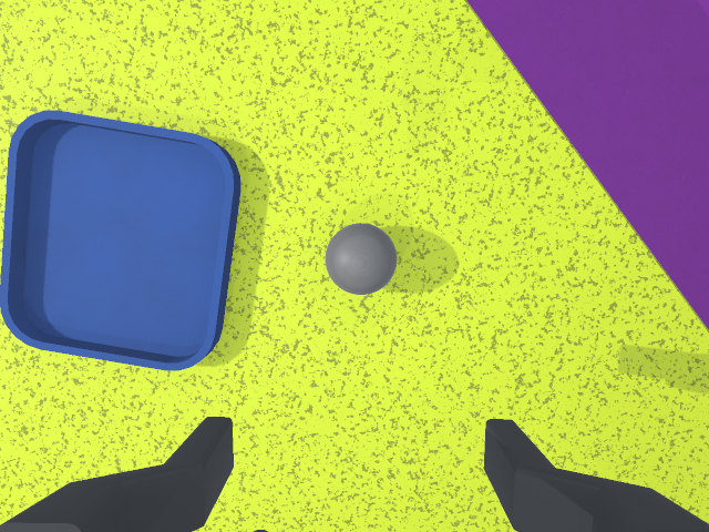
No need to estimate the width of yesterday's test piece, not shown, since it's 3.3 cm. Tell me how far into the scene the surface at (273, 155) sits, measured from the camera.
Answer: Around 27.6 cm
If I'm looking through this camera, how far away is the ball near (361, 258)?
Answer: Around 24 cm
